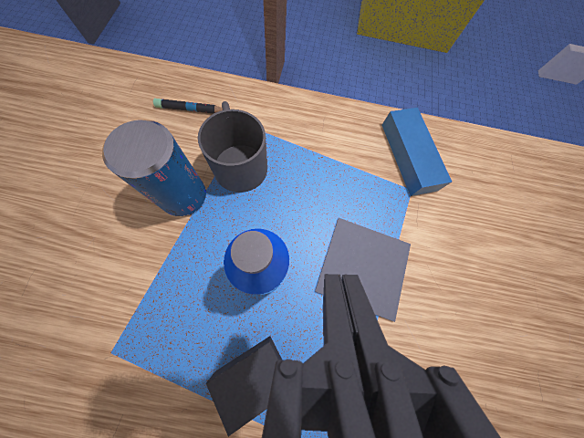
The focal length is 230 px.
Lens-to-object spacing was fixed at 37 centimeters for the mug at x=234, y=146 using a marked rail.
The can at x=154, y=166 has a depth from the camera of 22 centimeters.
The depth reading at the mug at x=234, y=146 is 37 centimeters.
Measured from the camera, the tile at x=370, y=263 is 33 centimeters away.
